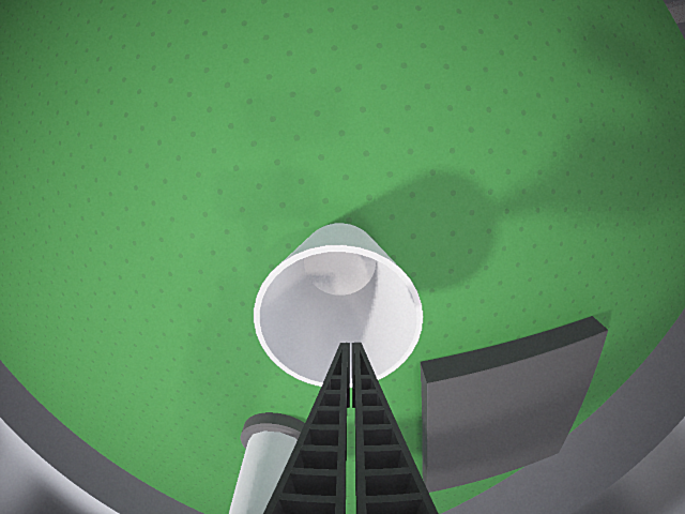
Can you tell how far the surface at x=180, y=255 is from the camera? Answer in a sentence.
The surface at x=180, y=255 is at a depth of 25.1 cm.

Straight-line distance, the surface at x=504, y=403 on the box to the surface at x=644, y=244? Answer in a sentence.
The Euclidean distance from the surface at x=504, y=403 on the box to the surface at x=644, y=244 measures 25.5 cm.

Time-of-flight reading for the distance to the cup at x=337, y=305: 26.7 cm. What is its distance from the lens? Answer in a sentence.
Measured from the camera, the cup at x=337, y=305 is 26.7 cm away.

